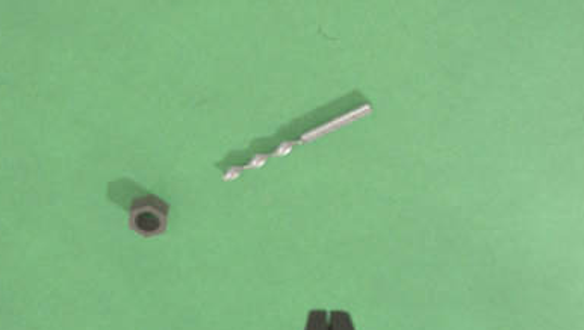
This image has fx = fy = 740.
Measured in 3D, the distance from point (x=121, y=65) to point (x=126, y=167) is 4 centimeters.
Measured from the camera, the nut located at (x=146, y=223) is 26 centimeters away.
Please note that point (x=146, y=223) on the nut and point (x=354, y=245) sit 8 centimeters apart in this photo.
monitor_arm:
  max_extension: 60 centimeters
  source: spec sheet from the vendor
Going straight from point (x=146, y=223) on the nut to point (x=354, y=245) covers 8 centimeters.
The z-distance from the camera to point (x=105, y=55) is 24 centimeters.
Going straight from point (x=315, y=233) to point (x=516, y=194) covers 8 centimeters.
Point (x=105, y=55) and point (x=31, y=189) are 7 centimeters apart.
